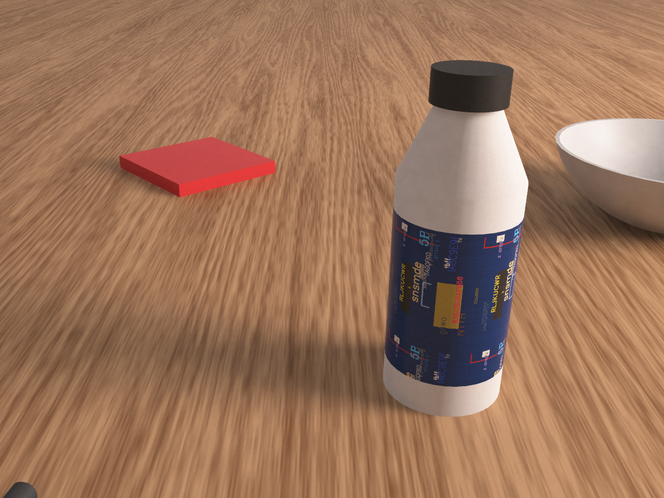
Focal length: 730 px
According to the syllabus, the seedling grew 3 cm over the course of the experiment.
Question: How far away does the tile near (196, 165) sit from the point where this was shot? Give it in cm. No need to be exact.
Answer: 56

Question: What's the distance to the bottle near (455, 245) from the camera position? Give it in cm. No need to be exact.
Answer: 27

